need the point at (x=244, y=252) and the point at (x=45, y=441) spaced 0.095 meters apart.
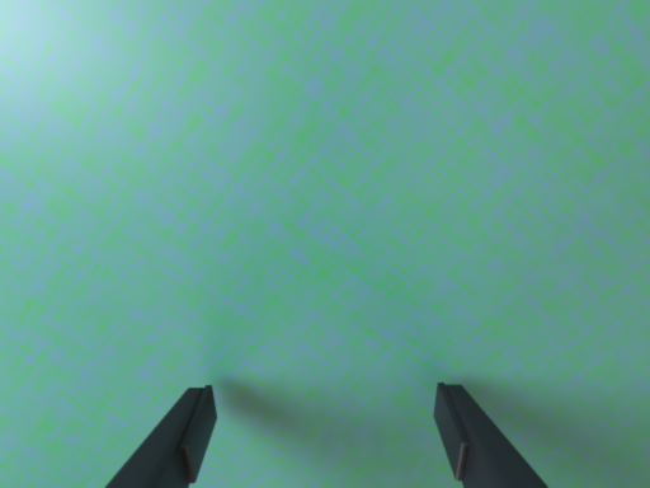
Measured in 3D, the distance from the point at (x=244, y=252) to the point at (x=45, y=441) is 0.105 meters.
